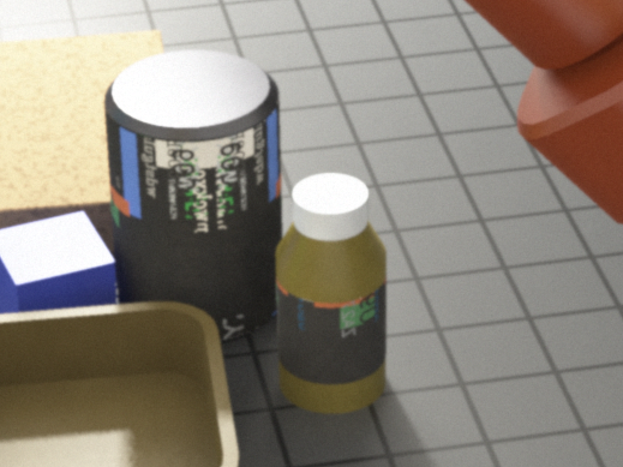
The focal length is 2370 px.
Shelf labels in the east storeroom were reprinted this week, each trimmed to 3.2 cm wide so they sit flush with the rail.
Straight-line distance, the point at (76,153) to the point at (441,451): 25.5 cm.
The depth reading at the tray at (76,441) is 97 cm.
